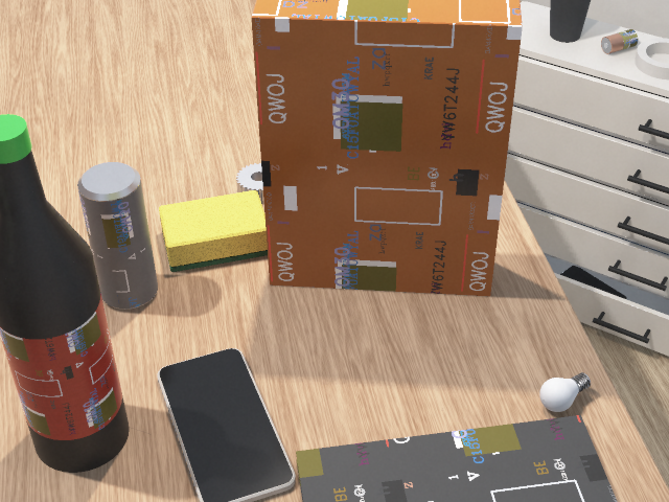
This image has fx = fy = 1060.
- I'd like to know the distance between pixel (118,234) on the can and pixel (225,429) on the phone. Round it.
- 19 cm
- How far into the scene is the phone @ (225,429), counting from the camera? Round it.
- 86 cm
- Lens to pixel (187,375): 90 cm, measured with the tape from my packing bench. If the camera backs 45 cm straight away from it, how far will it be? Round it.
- 135 cm
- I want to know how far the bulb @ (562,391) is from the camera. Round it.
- 86 cm
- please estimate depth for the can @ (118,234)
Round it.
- 91 cm
